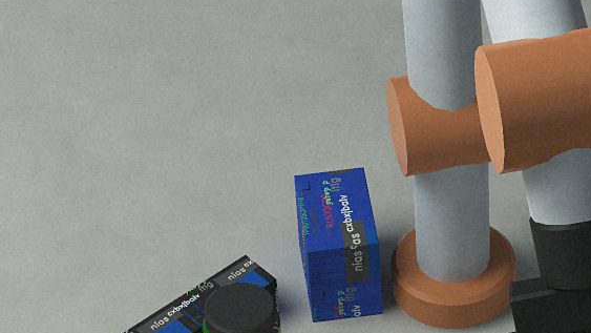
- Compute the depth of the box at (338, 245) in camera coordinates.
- Approximately 2.51 meters
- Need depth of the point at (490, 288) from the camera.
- Approximately 2.53 meters
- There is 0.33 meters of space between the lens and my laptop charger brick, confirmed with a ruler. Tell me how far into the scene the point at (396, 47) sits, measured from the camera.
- Approximately 2.8 meters
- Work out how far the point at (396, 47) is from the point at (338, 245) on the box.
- Approximately 0.35 meters
